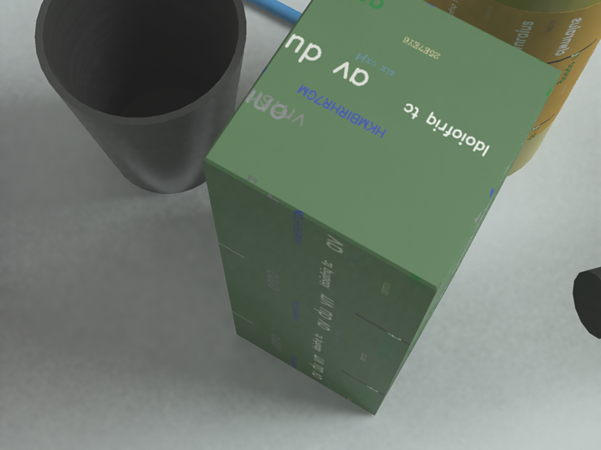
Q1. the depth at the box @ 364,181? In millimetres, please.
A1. Around 265 millimeters

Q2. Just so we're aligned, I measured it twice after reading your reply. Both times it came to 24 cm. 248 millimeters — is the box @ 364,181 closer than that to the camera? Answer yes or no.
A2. Yes

